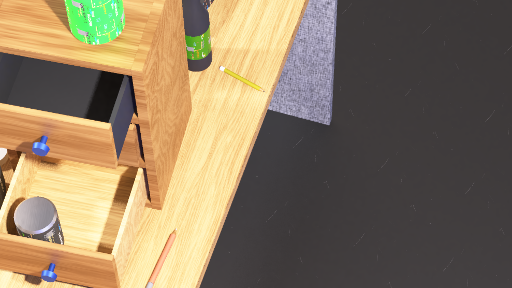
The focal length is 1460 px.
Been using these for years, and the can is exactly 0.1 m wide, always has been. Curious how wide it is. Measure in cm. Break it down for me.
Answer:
Real size = 10.0 cm (given)
So the width is 10.0 cm.
